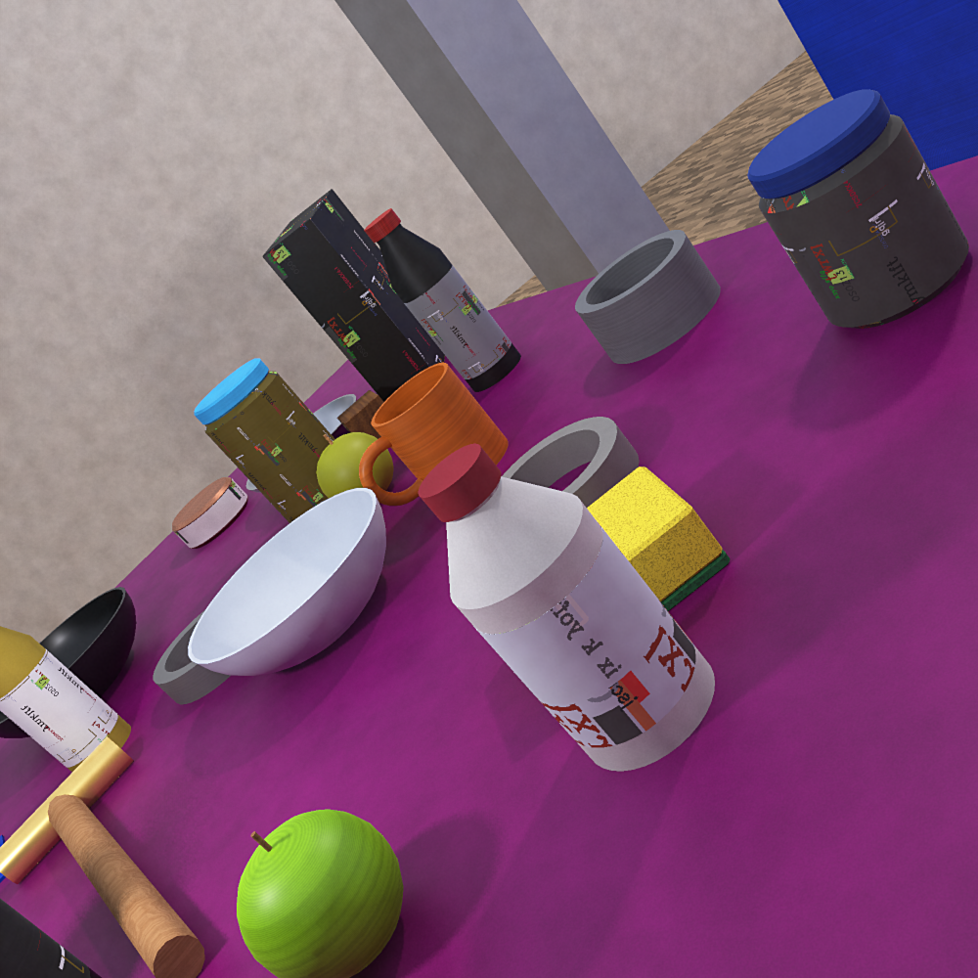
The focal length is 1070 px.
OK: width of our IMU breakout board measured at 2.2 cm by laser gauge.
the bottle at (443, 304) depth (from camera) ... 91.1 cm.
